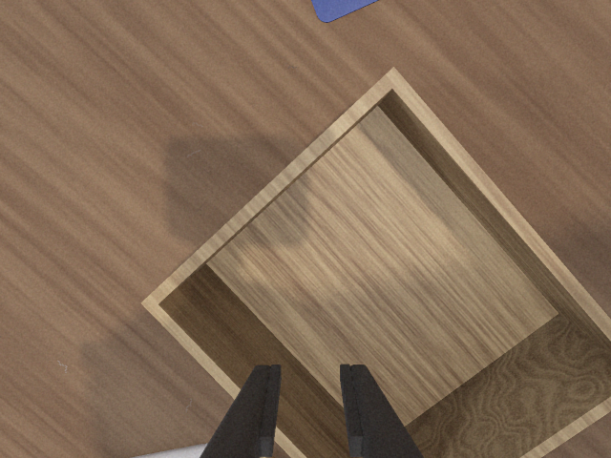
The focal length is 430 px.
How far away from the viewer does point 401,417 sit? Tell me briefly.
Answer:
Maybe 0.148 m.
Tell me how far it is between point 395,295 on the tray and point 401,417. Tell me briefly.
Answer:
approx 0.044 m
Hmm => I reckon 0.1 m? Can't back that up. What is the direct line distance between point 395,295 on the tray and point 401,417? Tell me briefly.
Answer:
Roughly 0.044 m in a straight line.
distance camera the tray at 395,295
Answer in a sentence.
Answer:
I'd estimate 0.14 m.
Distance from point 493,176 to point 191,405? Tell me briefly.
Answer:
approx 0.13 m
